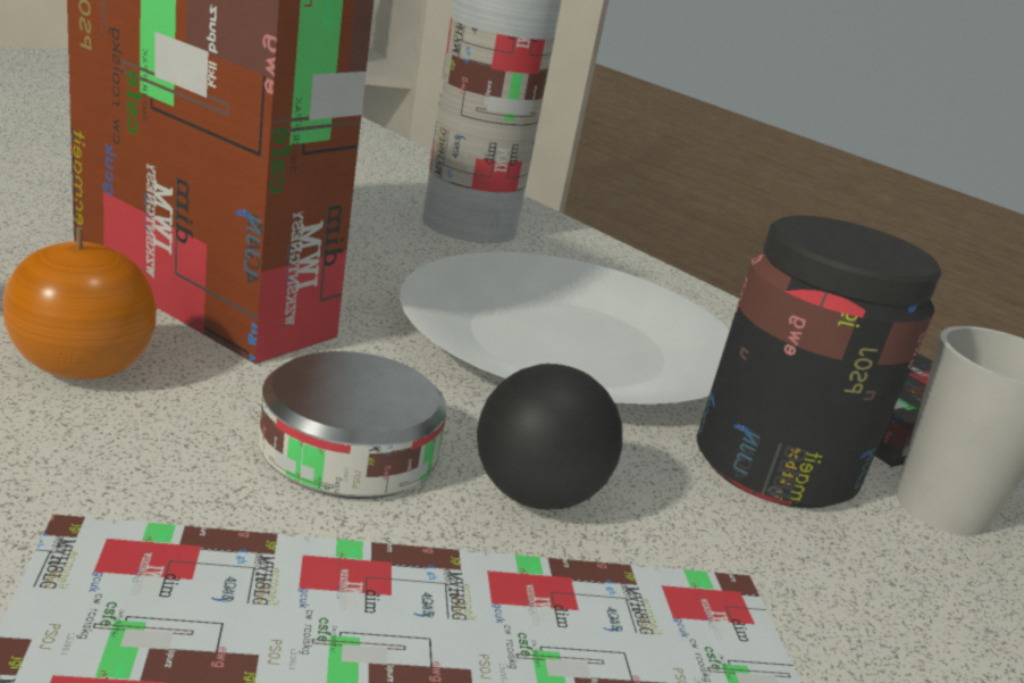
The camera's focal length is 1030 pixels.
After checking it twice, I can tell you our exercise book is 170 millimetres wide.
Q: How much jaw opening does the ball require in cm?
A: It measures about 6.4 centimetres.
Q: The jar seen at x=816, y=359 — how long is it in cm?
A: Probably 14.4 centimetres.
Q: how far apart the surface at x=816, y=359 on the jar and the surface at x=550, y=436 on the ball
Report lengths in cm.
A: Approximately 13.7 centimetres.
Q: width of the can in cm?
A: 8.1 centimetres wide.
